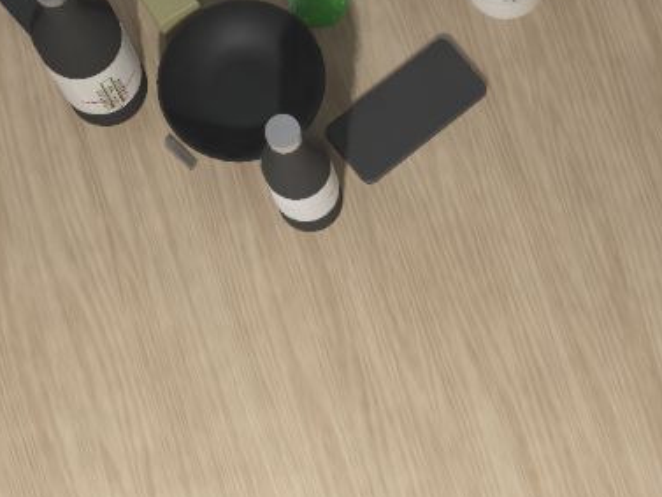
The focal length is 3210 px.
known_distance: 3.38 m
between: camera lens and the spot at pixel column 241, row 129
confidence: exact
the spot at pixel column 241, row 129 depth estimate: 3.38 m
